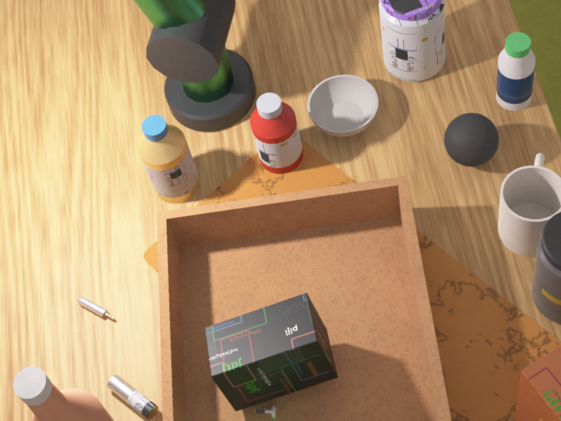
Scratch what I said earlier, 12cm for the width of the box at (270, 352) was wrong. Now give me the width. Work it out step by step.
Depth ≈ 117.4 cm
Endpoints: (210, 372), (327, 333)
Span in the image = √((327 − 210)² + (372 − 333)²) = 123 px
Focal length ≈ 1080 px
Real span = depth × span in the image ÷ focal length = 117.4 × 123 ÷ 1080 = 13.4 cm
